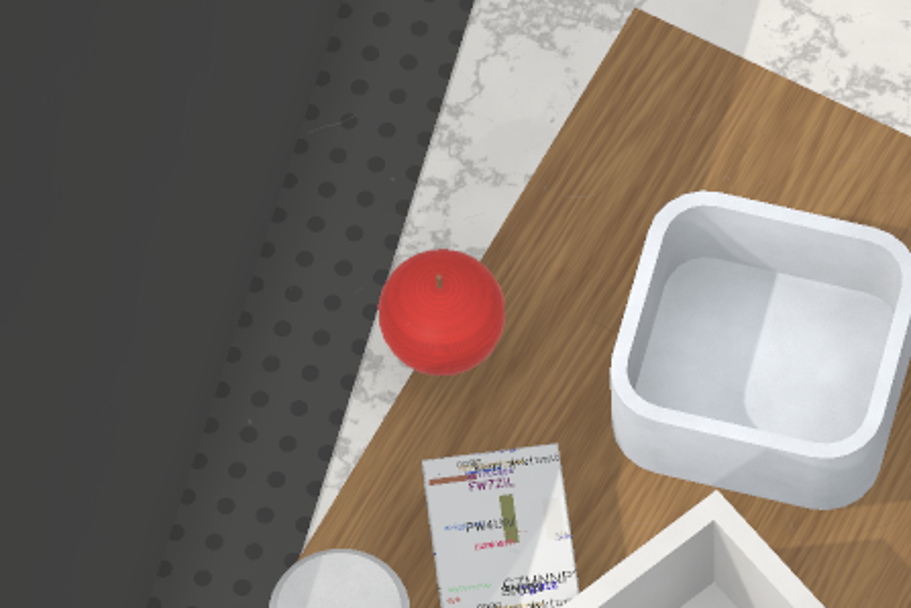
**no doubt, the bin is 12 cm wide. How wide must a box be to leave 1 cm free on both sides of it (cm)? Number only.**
14

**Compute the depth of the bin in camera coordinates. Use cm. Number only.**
289

